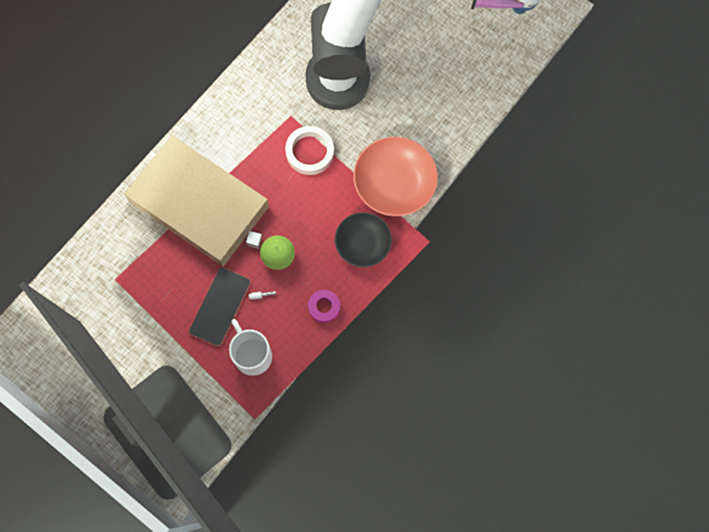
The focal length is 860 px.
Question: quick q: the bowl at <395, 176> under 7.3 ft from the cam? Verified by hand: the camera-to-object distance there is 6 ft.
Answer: Yes.

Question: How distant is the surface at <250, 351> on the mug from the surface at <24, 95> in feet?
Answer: 4.3 ft

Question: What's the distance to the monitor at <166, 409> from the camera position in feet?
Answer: 5.5 ft.

